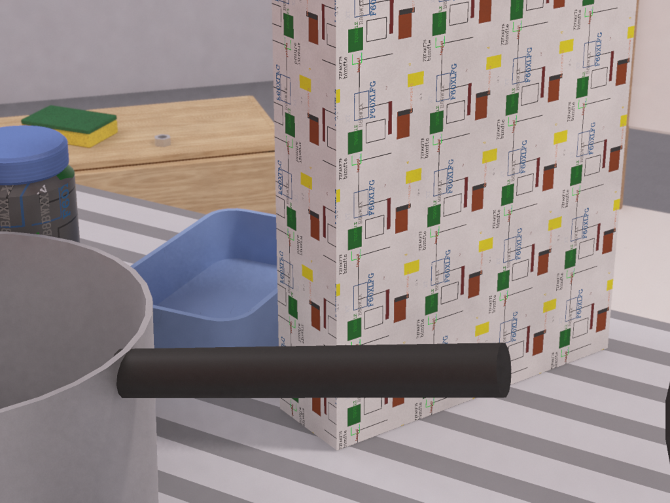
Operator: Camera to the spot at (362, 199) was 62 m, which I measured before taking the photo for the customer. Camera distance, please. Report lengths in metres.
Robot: About 0.716 m, going by the photo. Is 62 m a typo?
